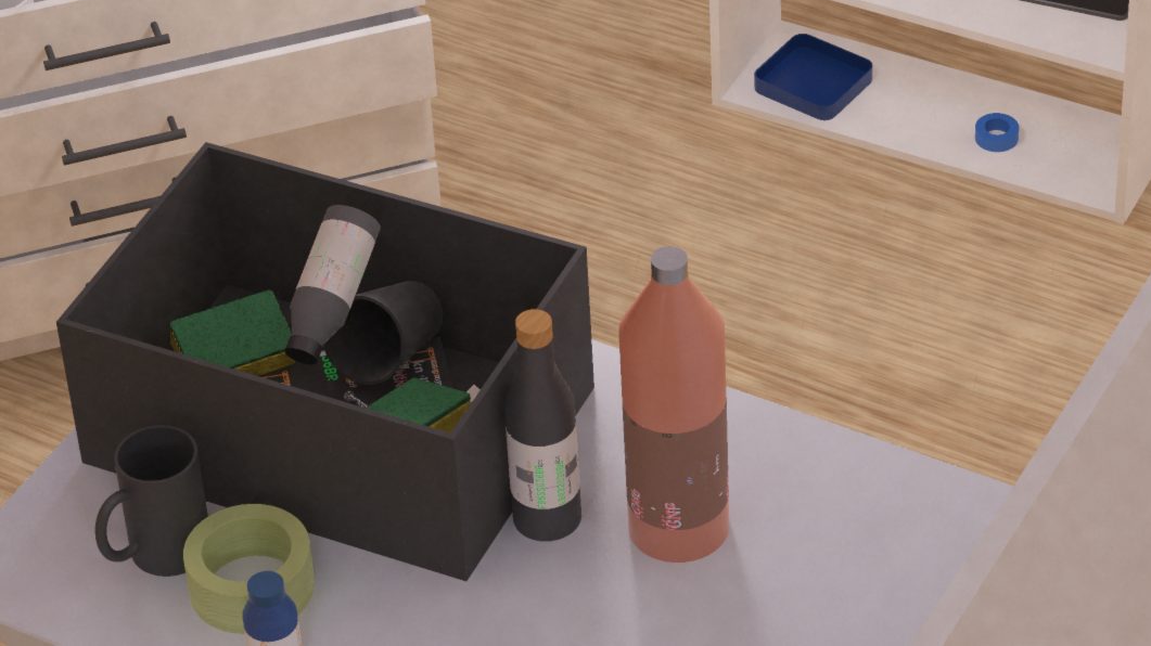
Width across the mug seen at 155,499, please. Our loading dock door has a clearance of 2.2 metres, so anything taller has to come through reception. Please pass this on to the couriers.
0.08 metres
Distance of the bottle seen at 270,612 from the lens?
3.01 metres
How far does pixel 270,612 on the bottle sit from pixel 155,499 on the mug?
0.17 metres
